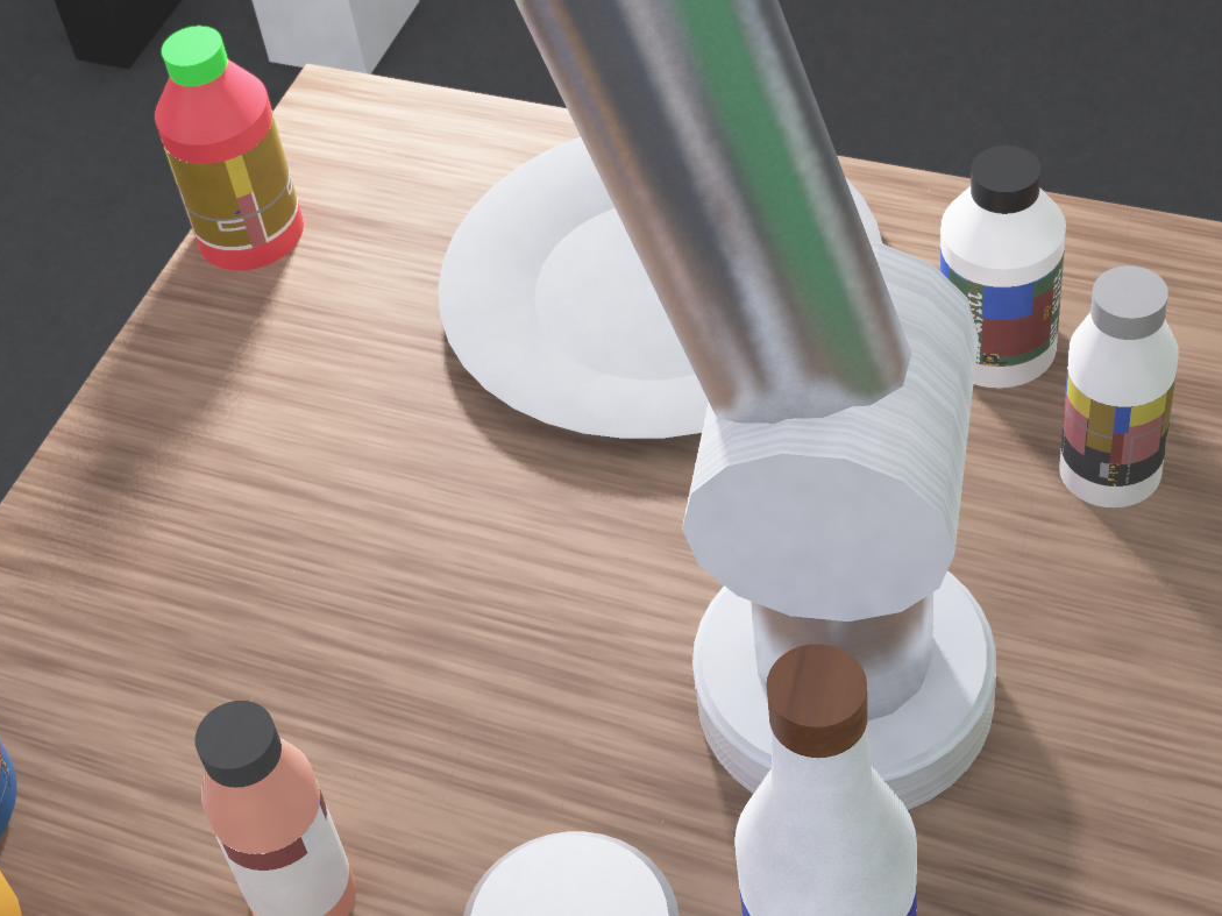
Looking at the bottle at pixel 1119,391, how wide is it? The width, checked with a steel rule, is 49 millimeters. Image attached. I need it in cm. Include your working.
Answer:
Real size = 4.9 cm (from the question)
No estimate is needed, so the answer is 4.9 cm.
